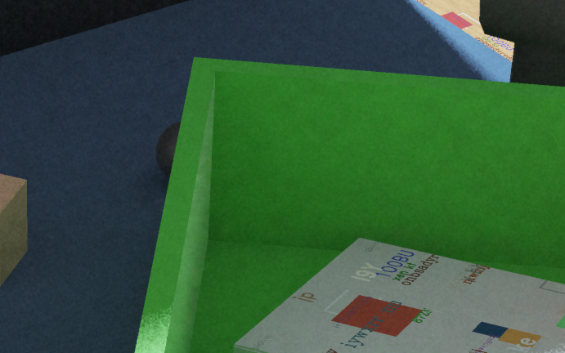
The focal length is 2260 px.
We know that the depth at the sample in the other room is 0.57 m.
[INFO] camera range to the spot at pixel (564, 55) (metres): 1.34
